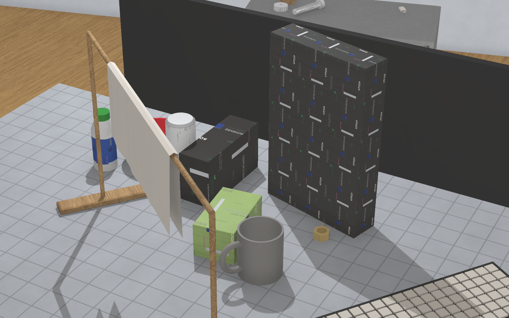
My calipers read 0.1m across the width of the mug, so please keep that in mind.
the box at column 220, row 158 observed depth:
1.73m
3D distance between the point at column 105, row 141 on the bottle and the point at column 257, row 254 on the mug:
0.46m
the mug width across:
0.1m
